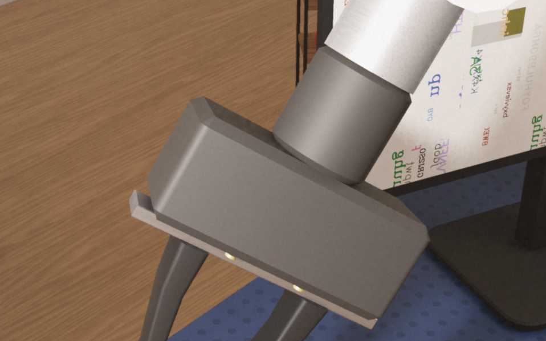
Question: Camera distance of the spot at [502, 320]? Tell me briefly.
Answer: The depth at the spot at [502, 320] is 86.9 centimetres.

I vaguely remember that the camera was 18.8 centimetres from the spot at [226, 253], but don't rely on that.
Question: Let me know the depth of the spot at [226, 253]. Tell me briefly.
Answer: The spot at [226, 253] is at a depth of 40.1 centimetres.

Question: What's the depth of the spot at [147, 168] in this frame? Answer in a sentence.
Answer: Along the camera's viewing axis, the spot at [147, 168] is 290.9 centimetres out.

